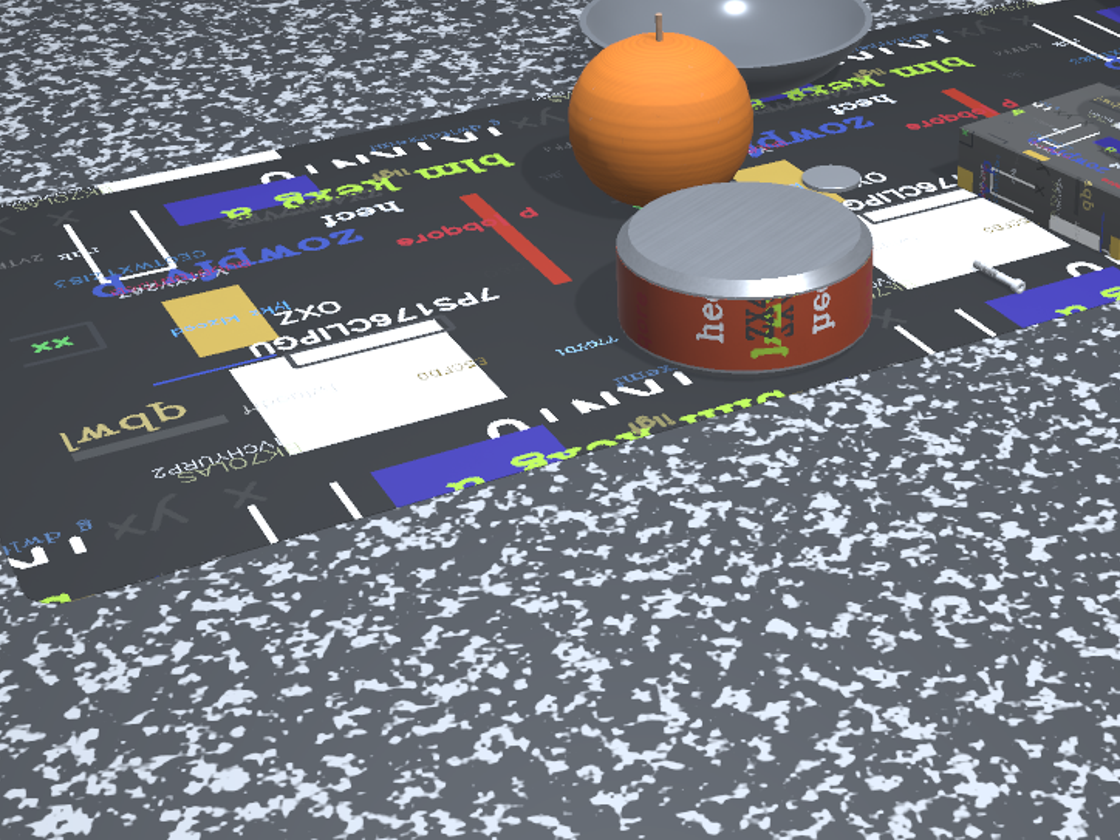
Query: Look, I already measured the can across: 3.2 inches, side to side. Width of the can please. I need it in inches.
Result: 3.2 inches.
